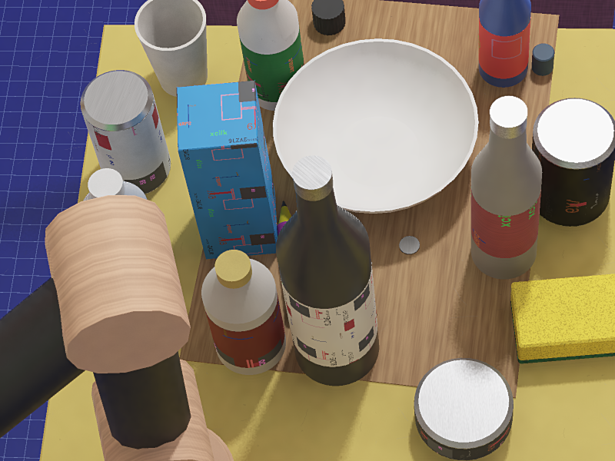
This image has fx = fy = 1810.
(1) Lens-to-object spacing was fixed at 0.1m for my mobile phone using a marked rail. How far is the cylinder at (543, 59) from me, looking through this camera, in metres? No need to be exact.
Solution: about 1.7m
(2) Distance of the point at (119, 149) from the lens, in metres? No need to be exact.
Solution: about 1.6m
